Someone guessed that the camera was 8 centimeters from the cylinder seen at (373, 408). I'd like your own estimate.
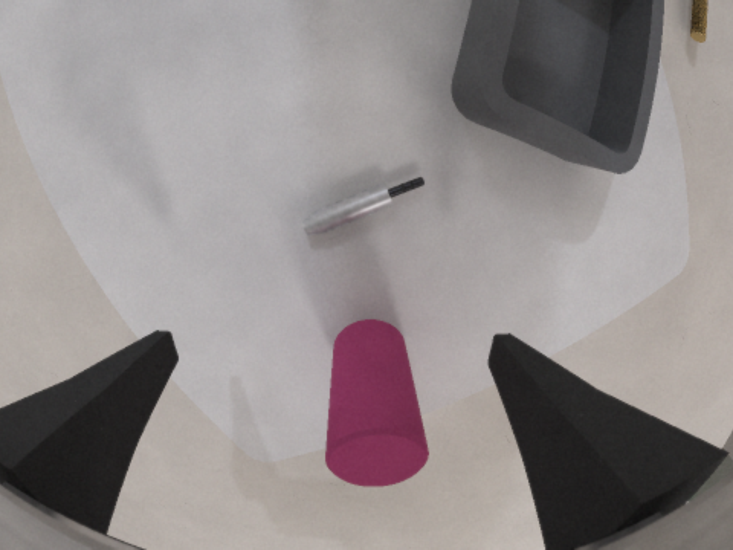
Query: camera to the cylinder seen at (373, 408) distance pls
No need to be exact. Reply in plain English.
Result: The distance between the lens and the cylinder seen at (373, 408) is 10 centimeters.
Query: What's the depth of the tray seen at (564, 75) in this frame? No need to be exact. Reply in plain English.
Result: The tray seen at (564, 75) is at a depth of 11 centimeters.
